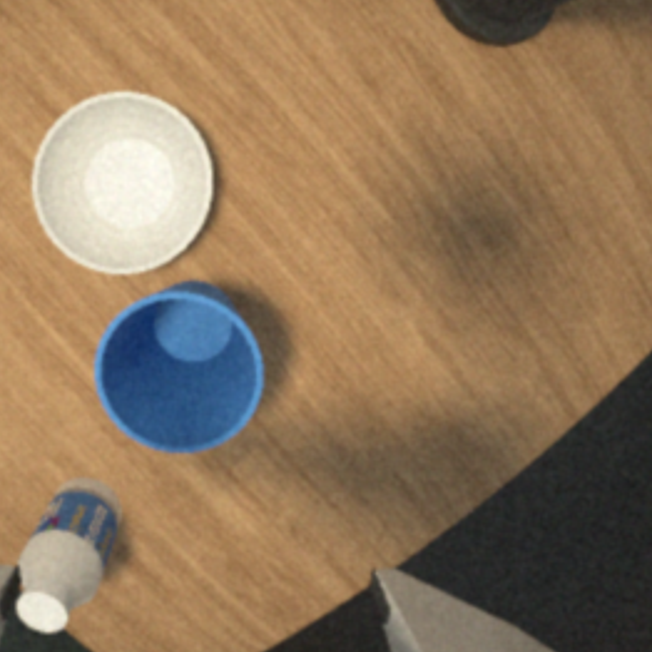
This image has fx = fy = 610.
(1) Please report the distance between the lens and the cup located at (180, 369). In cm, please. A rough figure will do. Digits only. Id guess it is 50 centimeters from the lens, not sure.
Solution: 37
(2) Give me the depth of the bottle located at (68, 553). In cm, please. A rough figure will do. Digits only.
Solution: 32
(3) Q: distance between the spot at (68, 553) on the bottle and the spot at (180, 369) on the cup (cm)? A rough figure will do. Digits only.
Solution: 13
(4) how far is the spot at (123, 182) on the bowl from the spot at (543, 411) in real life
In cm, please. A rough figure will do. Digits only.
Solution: 34
